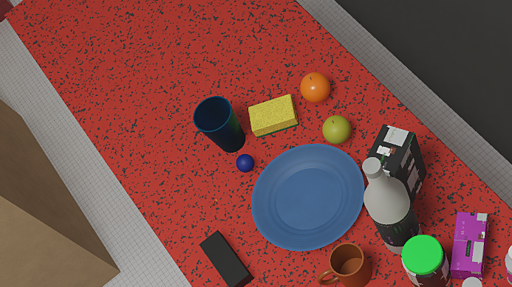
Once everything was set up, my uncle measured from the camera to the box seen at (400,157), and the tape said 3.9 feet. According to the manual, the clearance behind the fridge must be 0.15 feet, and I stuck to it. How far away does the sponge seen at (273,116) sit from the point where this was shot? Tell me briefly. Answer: 4.7 feet.
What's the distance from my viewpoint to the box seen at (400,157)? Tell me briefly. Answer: 3.9 feet, going by the figure you gave.
